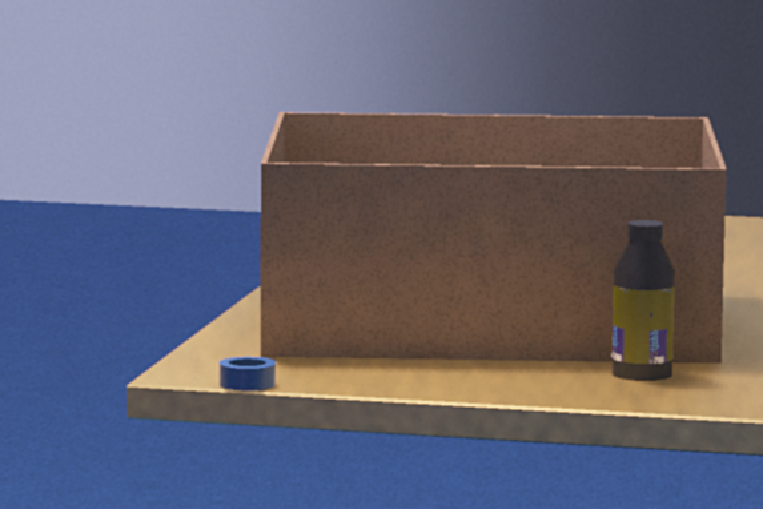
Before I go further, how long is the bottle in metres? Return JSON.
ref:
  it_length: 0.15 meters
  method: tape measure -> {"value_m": 0.15}
